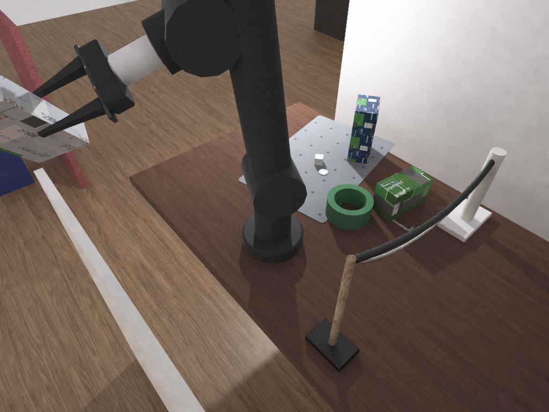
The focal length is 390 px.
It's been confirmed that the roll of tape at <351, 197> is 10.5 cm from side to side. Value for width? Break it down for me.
Physical span ≈ 10.5 cm (as stated)
No estimate is needed, so the answer is 10.5 cm.
